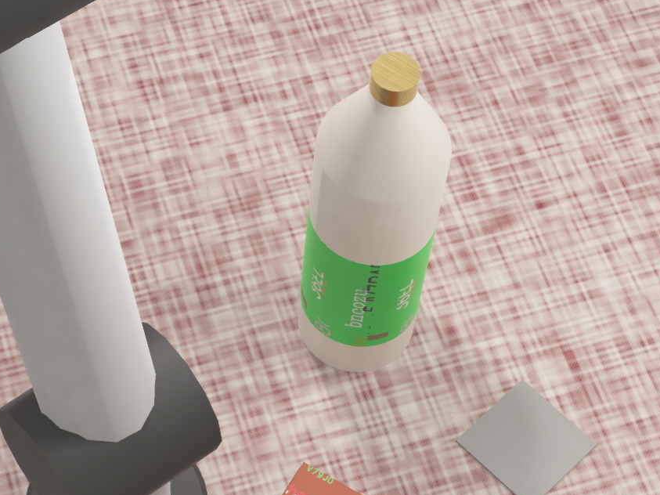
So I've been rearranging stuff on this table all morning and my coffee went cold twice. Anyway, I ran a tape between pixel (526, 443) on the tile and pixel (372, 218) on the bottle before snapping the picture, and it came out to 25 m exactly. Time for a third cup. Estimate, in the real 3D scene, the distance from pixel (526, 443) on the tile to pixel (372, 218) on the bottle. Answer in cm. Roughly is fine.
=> That 25 m doesn't fit this picture. I'd estimate 25 cm.
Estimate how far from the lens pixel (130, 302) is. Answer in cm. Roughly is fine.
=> 101 cm
